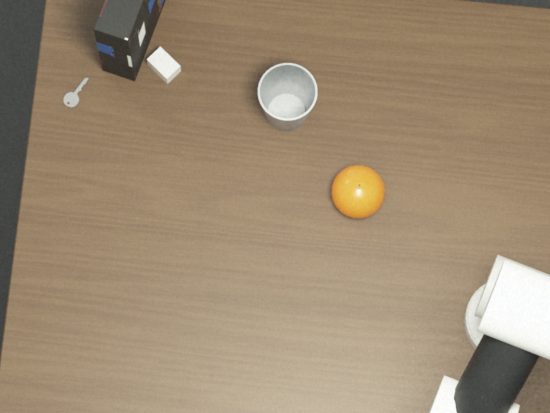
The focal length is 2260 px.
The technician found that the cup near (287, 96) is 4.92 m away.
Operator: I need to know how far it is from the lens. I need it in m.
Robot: 4.92
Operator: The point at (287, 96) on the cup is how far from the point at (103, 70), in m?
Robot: 0.41
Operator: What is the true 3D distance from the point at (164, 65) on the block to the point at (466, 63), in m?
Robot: 0.66
